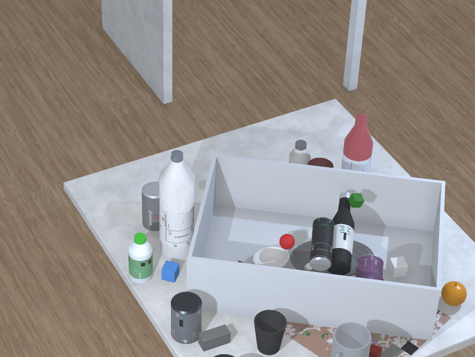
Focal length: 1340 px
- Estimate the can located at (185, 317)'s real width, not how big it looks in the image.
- 0.07 m
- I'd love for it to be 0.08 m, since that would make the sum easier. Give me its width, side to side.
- 0.07 m
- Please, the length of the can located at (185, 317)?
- 0.13 m
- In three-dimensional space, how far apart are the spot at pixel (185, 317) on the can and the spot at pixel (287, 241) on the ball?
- 0.39 m
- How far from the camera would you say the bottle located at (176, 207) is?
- 3.31 m
